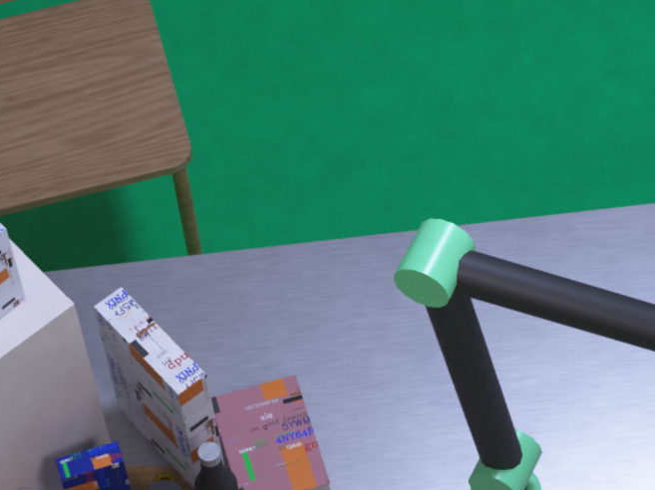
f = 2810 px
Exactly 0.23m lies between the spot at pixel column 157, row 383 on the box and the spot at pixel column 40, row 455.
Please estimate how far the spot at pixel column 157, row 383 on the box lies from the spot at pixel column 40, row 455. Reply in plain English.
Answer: The straight-line distance between the spot at pixel column 157, row 383 on the box and the spot at pixel column 40, row 455 is 0.23m.
